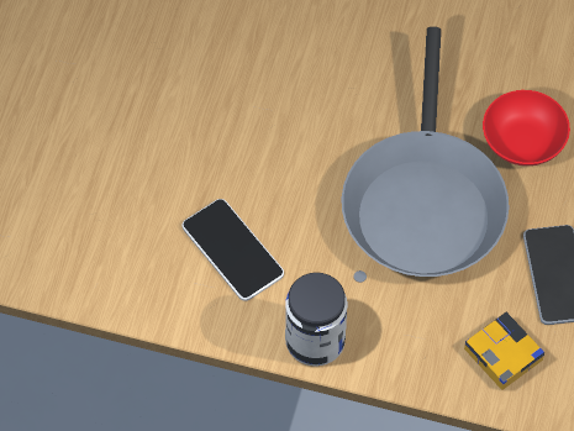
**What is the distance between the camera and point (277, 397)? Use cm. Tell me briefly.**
I'd estimate 417 centimetres.

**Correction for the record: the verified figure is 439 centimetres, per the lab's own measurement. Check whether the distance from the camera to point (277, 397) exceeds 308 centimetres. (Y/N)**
Y

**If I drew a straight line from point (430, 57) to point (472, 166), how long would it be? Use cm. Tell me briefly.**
Straight line: 19 centimetres.

